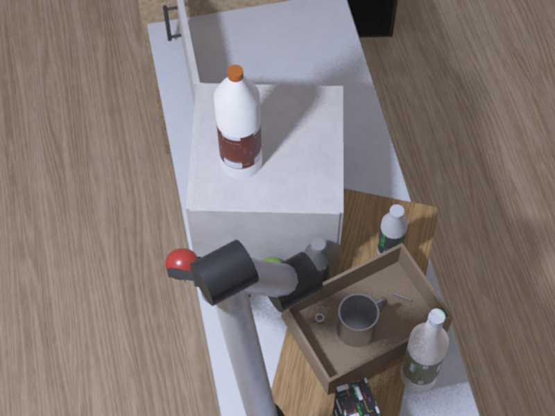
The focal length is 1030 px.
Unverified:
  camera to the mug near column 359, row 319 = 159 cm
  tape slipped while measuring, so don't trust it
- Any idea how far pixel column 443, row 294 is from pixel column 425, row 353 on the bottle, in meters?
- They're about 0.97 m apart.
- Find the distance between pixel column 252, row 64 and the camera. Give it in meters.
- About 2.58 m from the camera.
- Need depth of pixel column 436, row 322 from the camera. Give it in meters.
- Depth: 1.9 m.
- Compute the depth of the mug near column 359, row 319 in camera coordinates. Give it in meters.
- Depth: 2.22 m.
